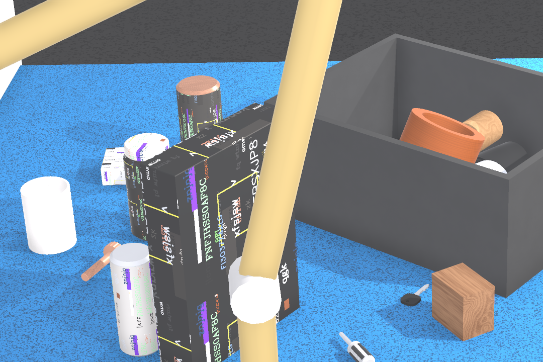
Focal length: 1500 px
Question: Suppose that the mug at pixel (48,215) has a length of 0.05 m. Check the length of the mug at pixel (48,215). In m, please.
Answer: 0.05

